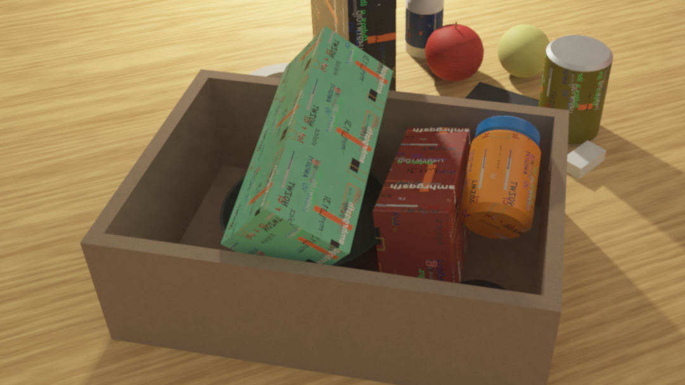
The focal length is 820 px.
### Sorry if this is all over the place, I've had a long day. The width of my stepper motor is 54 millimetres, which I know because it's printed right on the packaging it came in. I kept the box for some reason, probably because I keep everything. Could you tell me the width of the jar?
62 millimetres.

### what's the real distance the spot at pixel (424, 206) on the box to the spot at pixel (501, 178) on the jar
80 millimetres.

